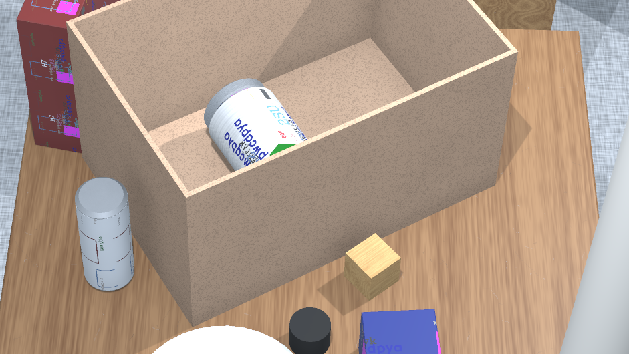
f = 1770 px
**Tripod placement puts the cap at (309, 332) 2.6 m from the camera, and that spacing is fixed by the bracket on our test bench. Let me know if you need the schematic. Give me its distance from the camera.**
According to the information above, 2.6 m.

